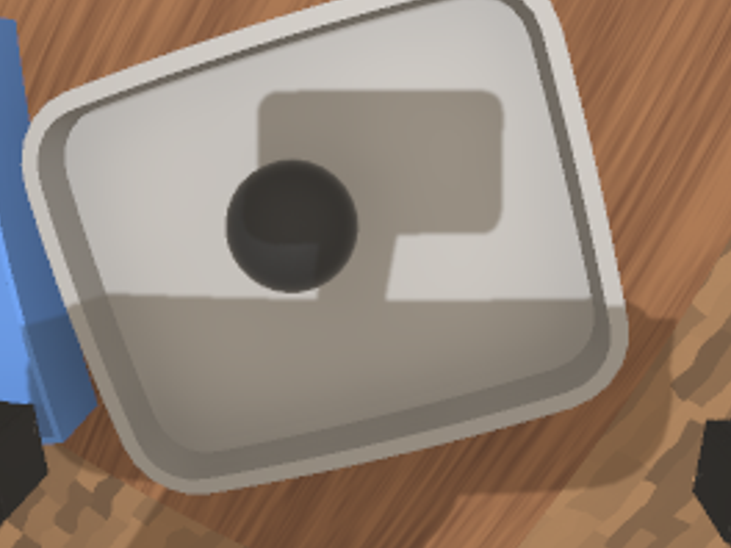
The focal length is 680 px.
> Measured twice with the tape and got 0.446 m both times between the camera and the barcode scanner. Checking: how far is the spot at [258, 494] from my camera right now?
0.254 m.
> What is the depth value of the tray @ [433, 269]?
0.224 m.
